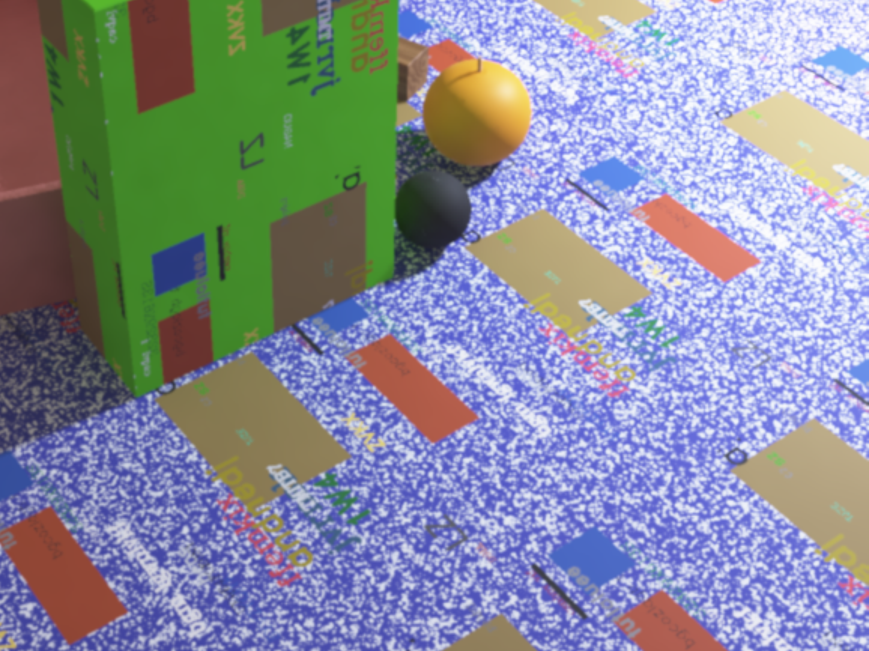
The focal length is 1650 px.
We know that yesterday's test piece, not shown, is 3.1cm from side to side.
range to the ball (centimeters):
88.2
